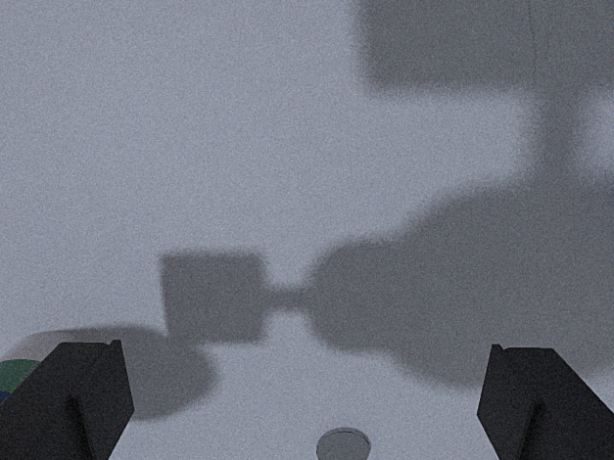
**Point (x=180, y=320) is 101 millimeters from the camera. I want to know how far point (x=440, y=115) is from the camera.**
The depth is 84 millimeters.

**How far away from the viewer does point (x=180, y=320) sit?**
Depth: 101 millimeters.

